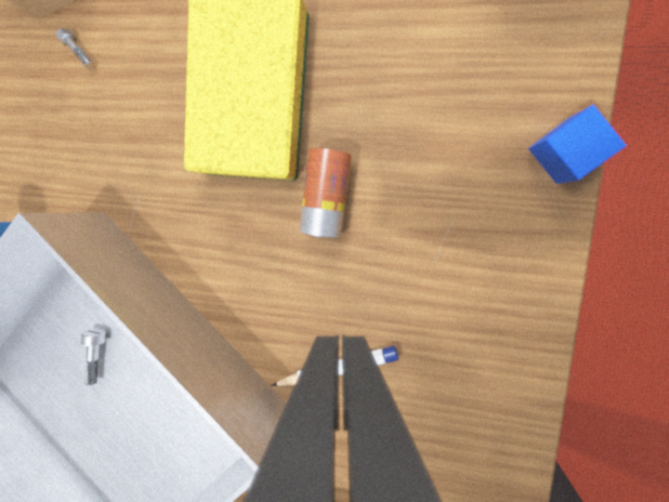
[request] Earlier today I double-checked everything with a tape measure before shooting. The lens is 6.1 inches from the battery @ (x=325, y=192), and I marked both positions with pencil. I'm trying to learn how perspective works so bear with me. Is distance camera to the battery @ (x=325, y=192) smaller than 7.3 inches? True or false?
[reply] true
